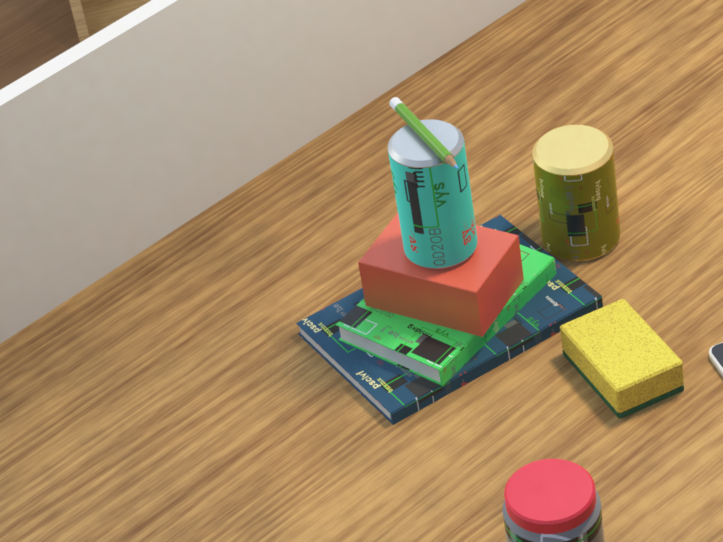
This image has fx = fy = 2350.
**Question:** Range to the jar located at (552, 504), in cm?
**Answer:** 183 centimeters

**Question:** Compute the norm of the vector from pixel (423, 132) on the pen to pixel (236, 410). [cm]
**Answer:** 31 centimeters

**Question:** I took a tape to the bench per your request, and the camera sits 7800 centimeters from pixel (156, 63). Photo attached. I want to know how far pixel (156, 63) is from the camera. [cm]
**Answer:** About 220 centimeters, going by the photo. Is 7800 centimeters a typo?

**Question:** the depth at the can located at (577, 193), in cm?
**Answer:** 213 centimeters

